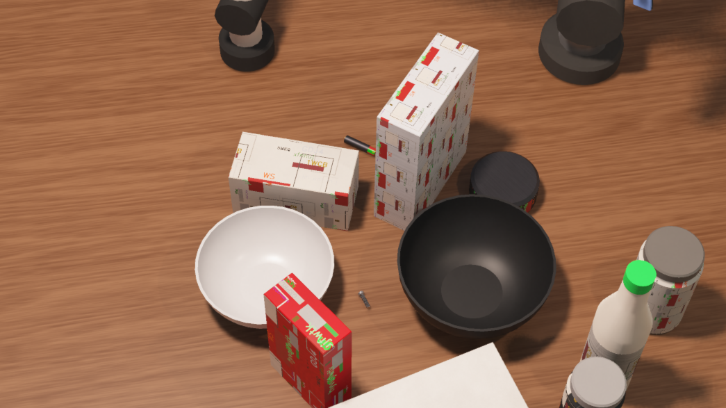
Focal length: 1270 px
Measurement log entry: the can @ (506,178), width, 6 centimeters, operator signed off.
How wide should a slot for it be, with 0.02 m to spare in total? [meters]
That would be 0.08 m.
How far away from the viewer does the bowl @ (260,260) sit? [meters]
The camera sees the bowl @ (260,260) at a depth of 1.07 m.
